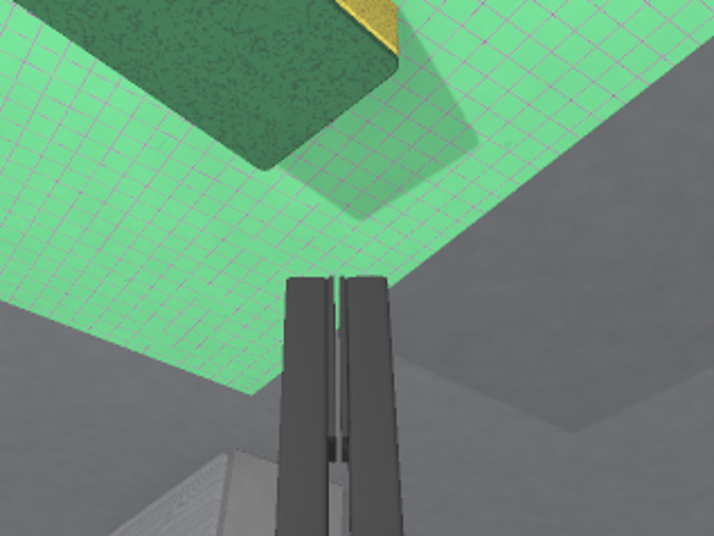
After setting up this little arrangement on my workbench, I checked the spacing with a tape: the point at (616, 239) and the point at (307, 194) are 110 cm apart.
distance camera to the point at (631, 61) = 29 cm
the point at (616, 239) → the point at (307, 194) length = 110 cm
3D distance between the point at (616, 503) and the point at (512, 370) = 76 cm
